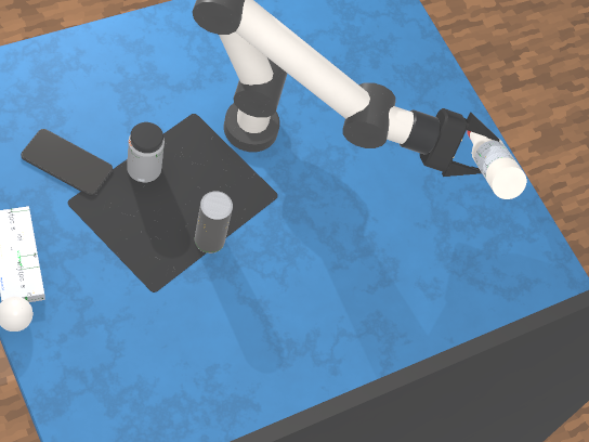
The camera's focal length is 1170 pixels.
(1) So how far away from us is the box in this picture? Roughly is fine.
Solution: 1.9 m
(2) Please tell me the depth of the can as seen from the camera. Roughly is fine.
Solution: 1.9 m
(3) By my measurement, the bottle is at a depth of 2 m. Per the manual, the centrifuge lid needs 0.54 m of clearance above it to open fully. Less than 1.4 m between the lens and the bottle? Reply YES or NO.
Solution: NO
